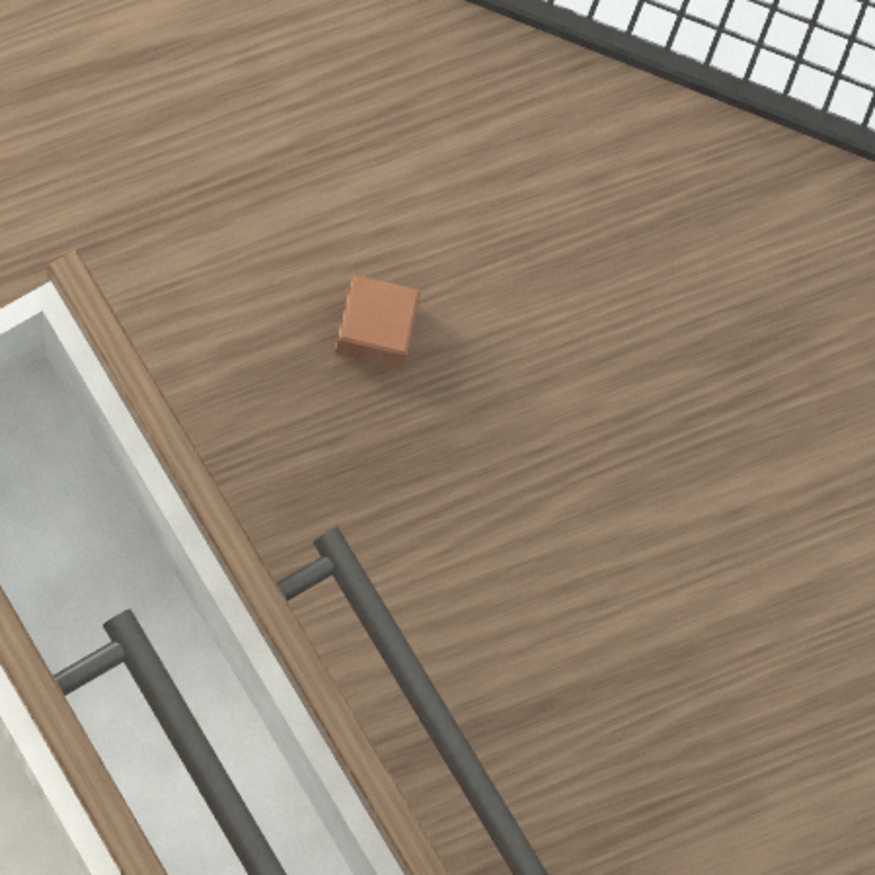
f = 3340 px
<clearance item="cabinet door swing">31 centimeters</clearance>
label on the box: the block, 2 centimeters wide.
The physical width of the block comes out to 2 centimeters.
